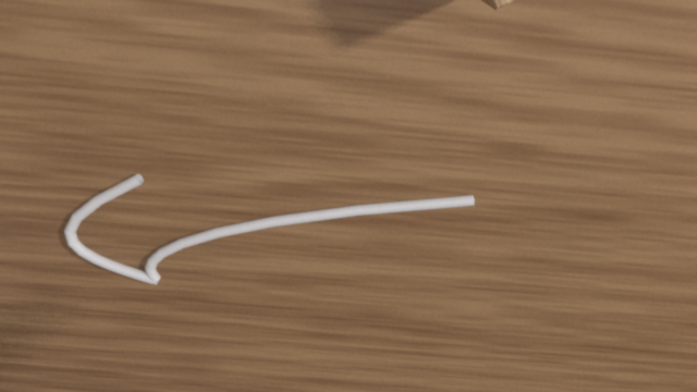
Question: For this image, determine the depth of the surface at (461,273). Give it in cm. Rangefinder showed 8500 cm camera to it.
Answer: Roughly 32.6 cm. The 8500 cm figure must have the wrong number or unit.

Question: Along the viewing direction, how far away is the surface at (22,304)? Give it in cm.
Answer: ~33.8 cm

